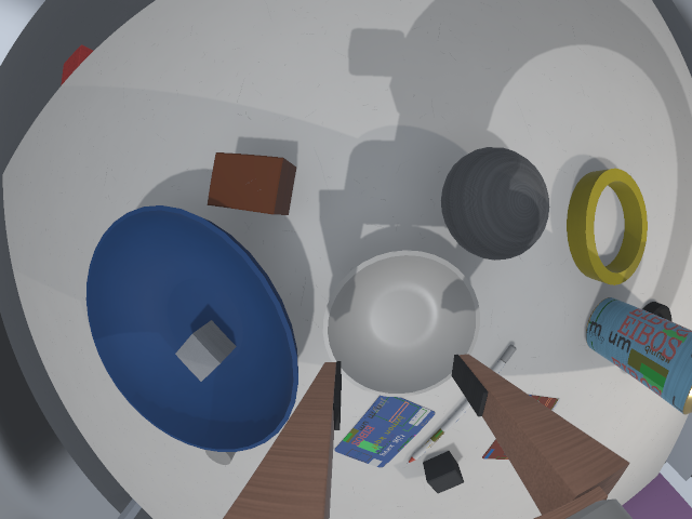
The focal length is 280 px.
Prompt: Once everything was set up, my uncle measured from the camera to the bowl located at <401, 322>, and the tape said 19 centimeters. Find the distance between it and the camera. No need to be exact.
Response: The depth is 19 centimeters.

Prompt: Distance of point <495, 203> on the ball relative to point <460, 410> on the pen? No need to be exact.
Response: Straight line: 17 centimeters.

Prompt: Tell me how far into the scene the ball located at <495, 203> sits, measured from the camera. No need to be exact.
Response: It's 12 centimeters away.

